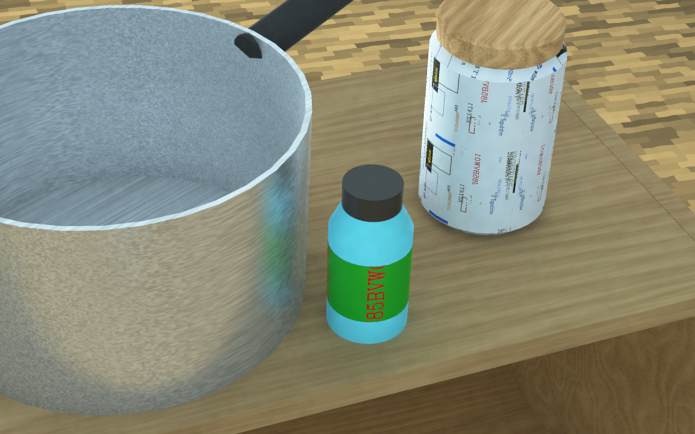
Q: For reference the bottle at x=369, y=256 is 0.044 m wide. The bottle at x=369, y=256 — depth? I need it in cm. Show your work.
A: Physical size ≈ 4.4 cm, as given
Edge pixels: (327, 252), (411, 255)
Apparent size = √((411 - 327)² + (255 - 252)²) = 84 px
Focal length ≈ 1250 px
Distance from the camera = focal length × physical size / apparent size = 1250 × 4.4 / 84 = 65.5 cm
